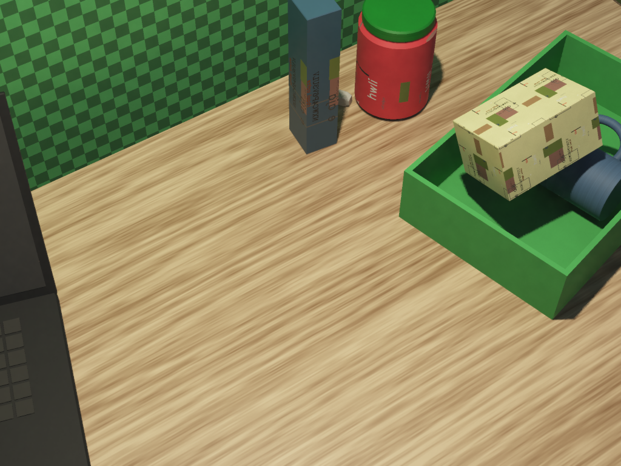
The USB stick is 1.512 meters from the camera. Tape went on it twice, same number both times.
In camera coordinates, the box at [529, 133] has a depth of 1.019 meters.
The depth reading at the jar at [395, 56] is 1.143 meters.
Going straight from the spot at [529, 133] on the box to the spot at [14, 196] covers 0.505 meters.
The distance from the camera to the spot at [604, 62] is 1.195 meters.
